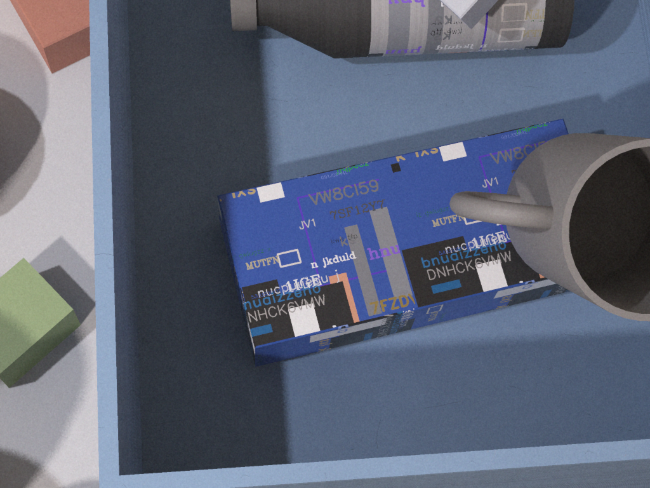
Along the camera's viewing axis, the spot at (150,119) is 27.5 inches out.
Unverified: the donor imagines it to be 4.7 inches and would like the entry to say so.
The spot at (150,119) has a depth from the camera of 27.5 inches.
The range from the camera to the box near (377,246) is 25.2 inches.
